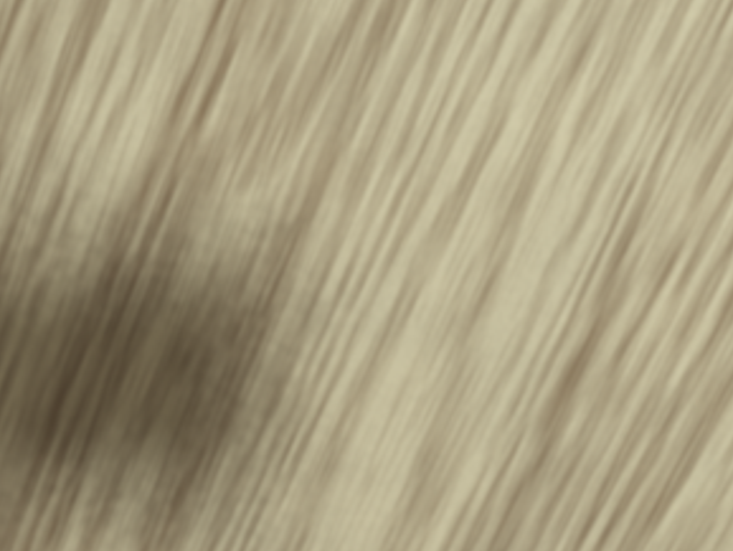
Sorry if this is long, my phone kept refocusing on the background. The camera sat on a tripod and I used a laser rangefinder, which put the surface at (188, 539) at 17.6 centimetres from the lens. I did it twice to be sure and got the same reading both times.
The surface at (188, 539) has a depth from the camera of 17.6 centimetres.
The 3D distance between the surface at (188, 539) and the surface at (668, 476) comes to 6.8 centimetres.
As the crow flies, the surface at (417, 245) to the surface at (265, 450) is 3.6 centimetres.
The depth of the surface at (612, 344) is 16.5 centimetres.
